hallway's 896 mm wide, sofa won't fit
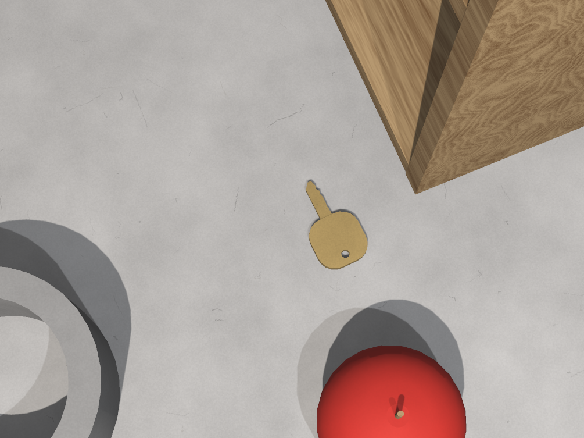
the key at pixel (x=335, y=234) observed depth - 477 mm
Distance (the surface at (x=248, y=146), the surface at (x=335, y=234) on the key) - 62 mm
